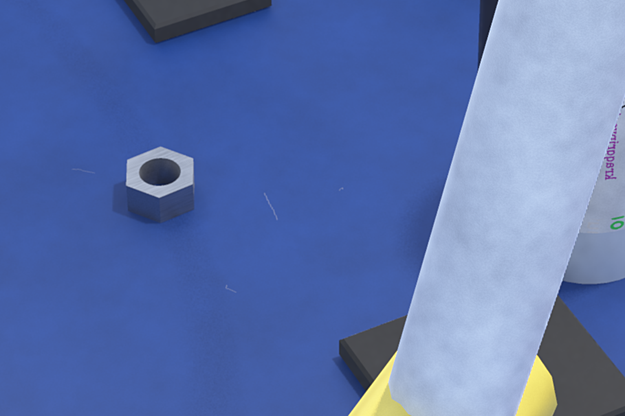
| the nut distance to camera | 1.75 meters |
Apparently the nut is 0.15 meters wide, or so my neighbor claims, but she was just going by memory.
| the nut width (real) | 0.04 meters |
